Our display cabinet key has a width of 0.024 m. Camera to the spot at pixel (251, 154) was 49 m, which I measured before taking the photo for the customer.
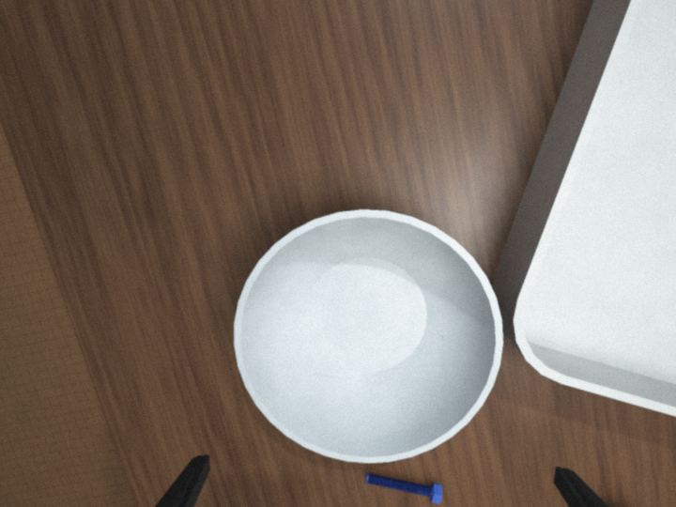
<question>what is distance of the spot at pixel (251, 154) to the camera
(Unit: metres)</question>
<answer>That 49 m doesn't fit this picture. I'd estimate 0.227 m.</answer>
